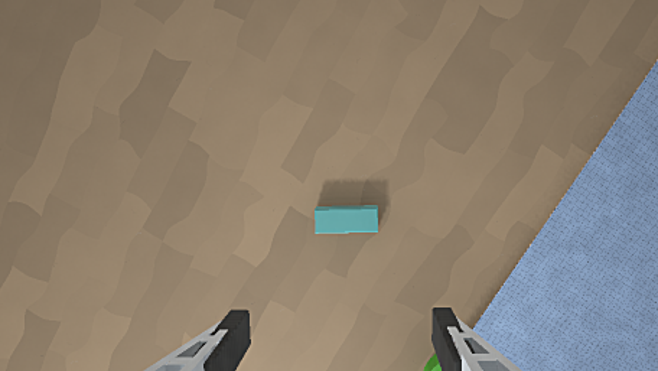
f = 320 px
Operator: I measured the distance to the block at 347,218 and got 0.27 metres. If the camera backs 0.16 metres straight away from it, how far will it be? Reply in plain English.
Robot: That comes to 0.43 metres.
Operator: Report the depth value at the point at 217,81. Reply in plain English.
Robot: The point at 217,81 sits 0.279 metres from the camera.
